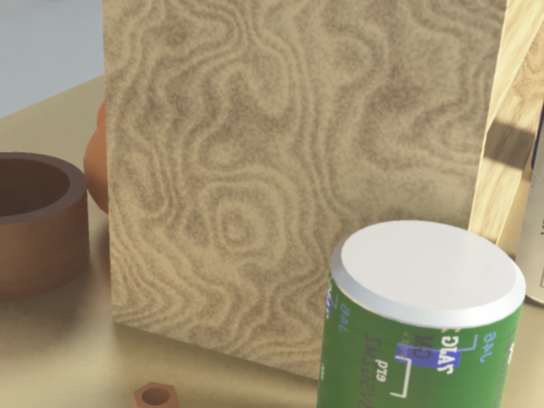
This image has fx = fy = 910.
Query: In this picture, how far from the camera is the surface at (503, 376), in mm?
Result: 345mm
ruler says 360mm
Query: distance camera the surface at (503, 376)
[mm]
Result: 360mm
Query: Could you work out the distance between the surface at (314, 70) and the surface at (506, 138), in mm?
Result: 404mm
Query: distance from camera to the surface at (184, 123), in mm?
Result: 442mm
